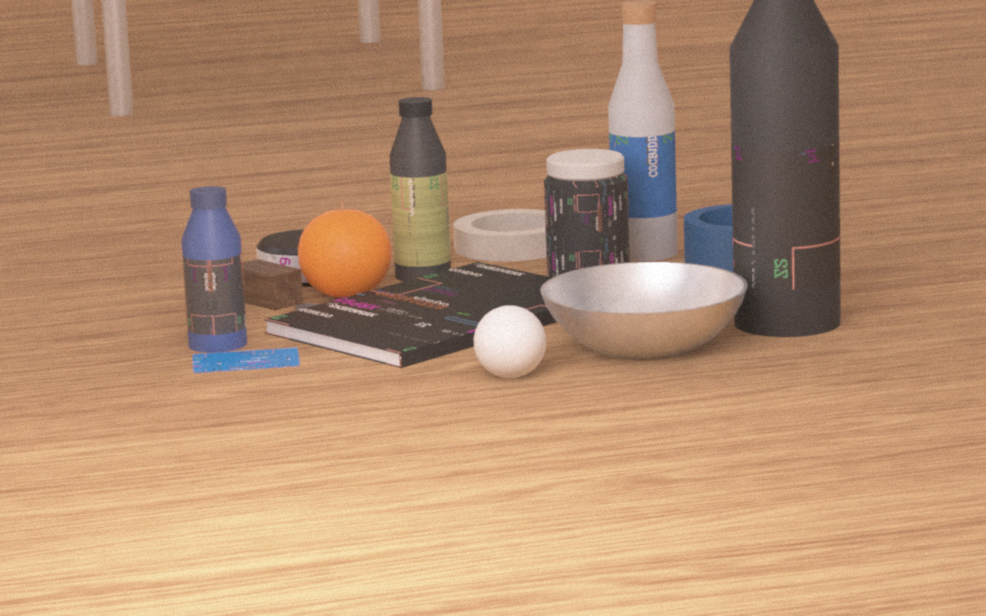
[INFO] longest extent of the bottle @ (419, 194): 16 centimeters
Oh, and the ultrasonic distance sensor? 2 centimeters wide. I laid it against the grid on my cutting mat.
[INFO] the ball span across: 6 centimeters
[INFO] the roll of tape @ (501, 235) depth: 262 centimeters
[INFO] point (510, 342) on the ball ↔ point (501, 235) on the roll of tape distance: 41 centimeters
